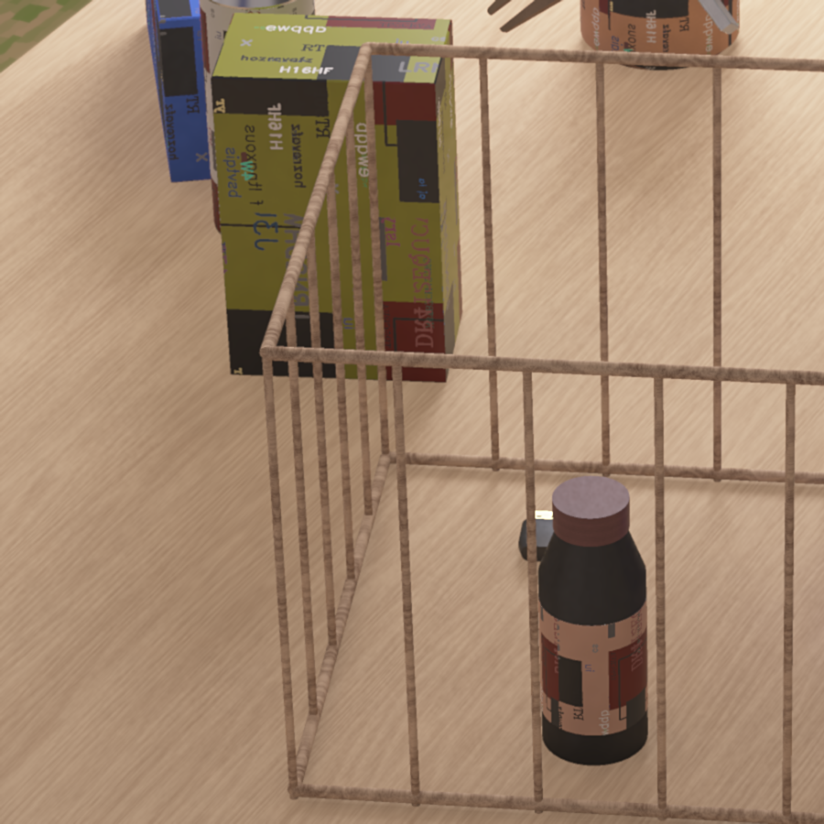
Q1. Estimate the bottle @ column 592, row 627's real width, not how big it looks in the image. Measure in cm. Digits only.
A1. 4

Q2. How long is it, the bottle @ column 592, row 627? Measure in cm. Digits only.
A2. 12

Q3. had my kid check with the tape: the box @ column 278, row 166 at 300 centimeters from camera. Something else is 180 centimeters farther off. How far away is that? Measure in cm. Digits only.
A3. 480

